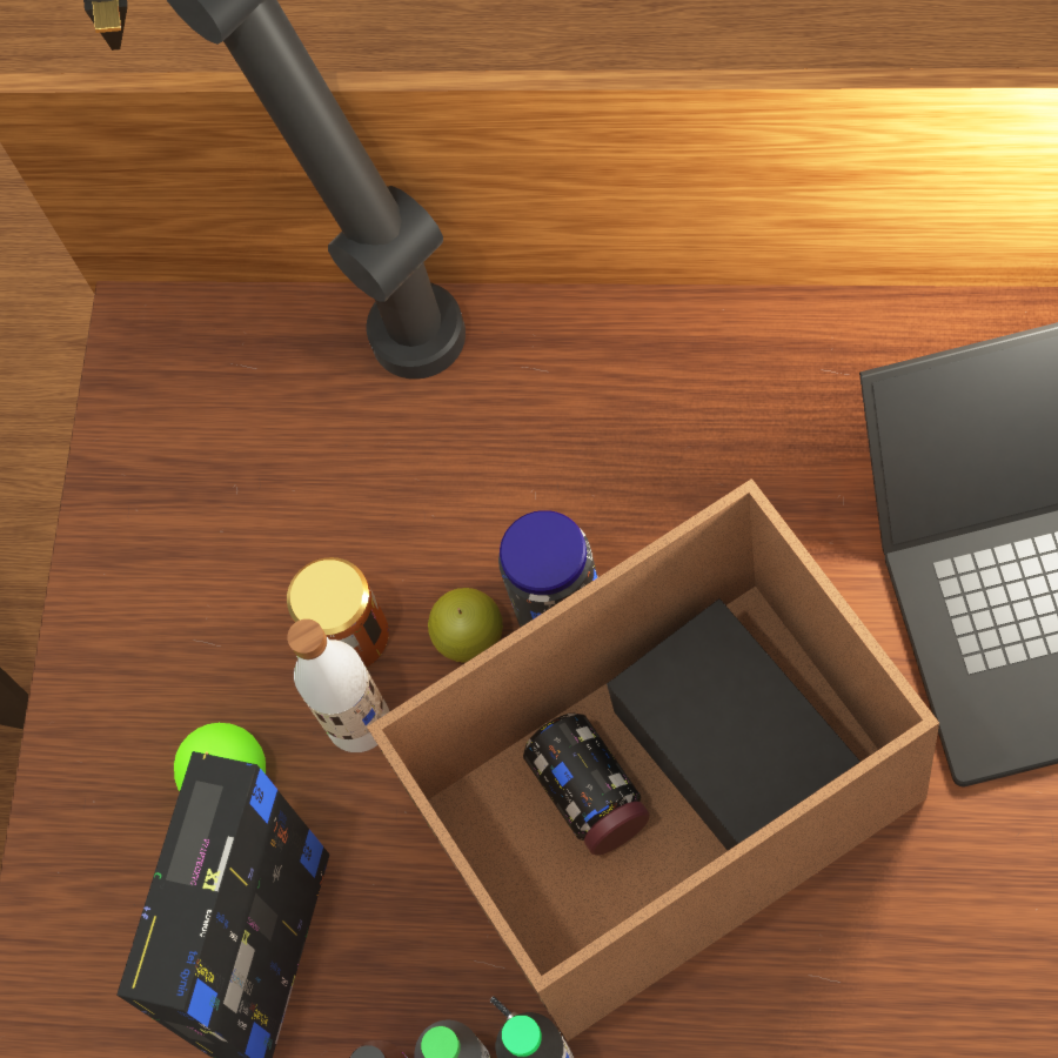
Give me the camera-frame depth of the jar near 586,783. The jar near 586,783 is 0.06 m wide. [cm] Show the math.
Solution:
Actual span = 6.0 cm (your figure)
Edge pixels: (555, 804), (616, 762)
Apparent span = sqrt((616 - 555)**2 + (804 - 762)**2) = 74 px
Focal length ~ 2210 px
Distance = focal length * actual span / apparent span = 2210 * 6.0 / 74 = 179.2 cm
